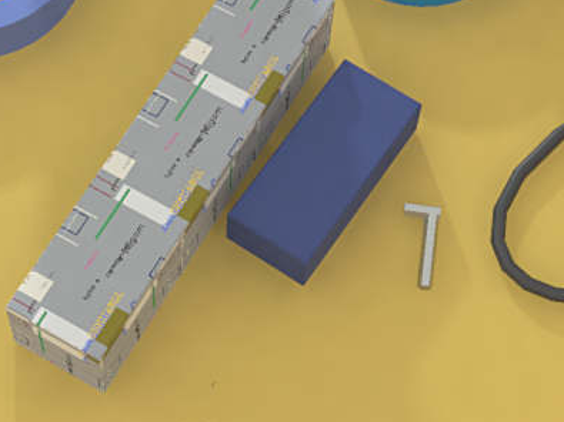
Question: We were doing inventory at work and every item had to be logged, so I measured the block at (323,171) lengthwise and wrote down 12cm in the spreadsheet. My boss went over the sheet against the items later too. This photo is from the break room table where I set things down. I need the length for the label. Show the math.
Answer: Actual size = 12.0 cm (from the question)
So the length is 12.0 cm.
